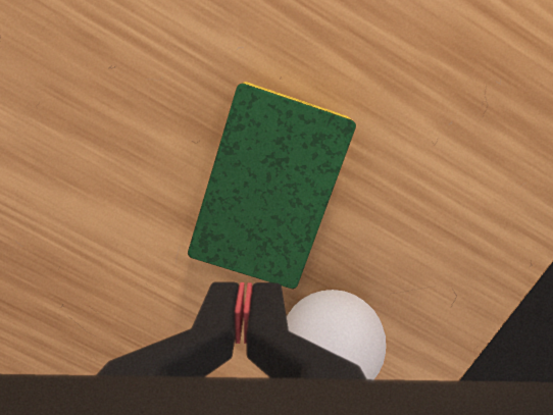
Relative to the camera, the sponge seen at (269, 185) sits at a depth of 27.1 centimetres.
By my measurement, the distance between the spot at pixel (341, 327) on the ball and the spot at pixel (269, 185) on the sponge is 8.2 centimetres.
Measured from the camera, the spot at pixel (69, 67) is 28.1 centimetres away.
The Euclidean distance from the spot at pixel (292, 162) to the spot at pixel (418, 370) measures 16.3 centimetres.
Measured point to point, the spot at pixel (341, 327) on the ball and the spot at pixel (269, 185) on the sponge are 8.2 centimetres apart.
